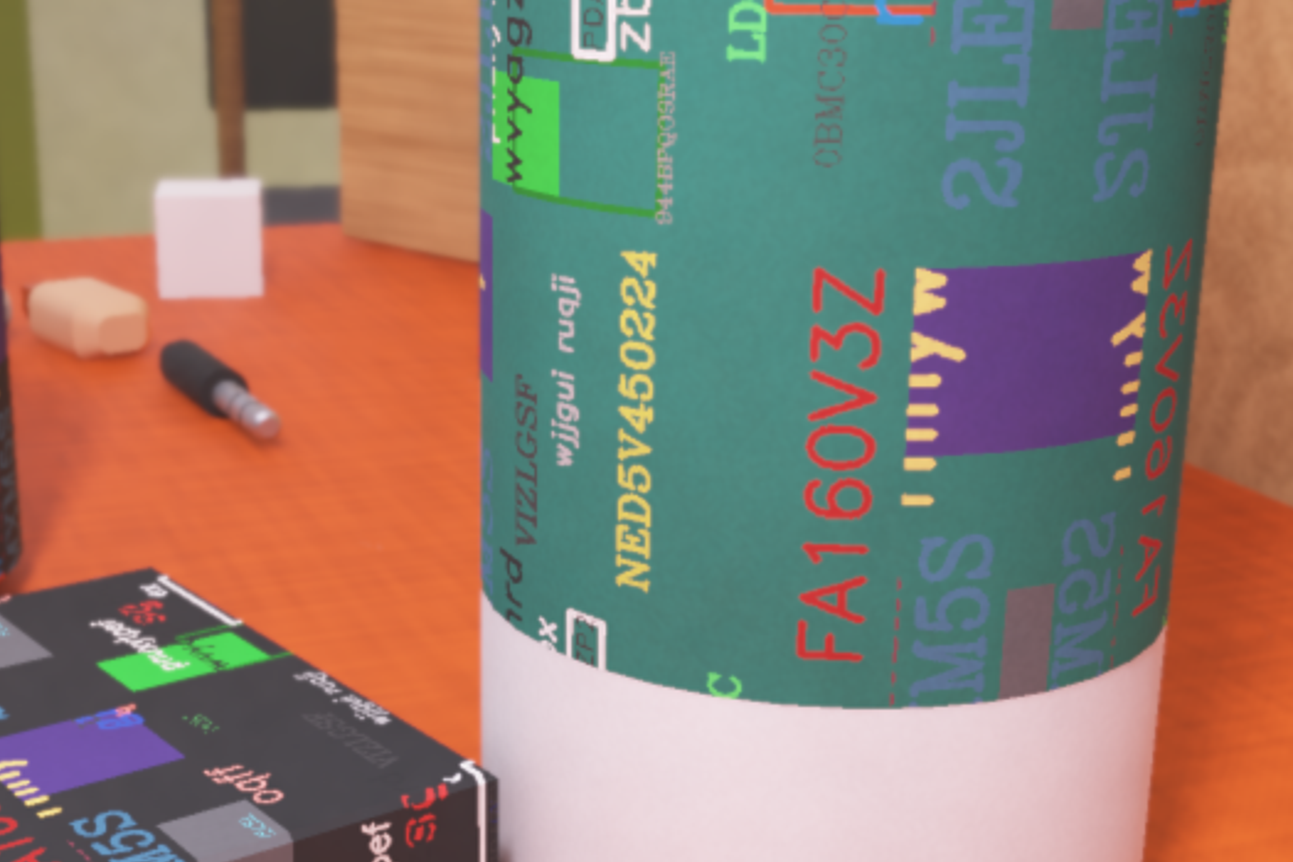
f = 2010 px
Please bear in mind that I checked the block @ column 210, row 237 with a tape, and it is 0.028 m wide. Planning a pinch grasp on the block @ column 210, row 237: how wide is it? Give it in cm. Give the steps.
Actual size ≈ 2.8 cm (as stated)
Answer: 2.8 cm
